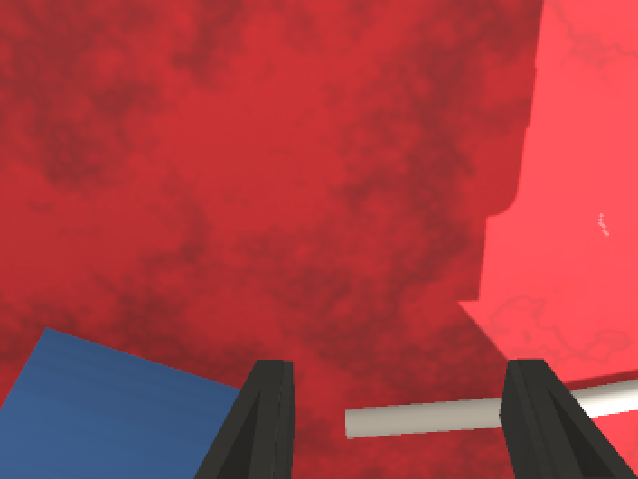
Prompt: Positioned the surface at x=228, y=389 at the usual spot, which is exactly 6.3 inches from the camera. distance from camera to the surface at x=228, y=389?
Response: 6.3 inches

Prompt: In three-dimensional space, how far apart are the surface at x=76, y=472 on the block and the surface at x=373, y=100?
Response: 3.2 inches

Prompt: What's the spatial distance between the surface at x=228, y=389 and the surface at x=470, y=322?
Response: 2.1 inches

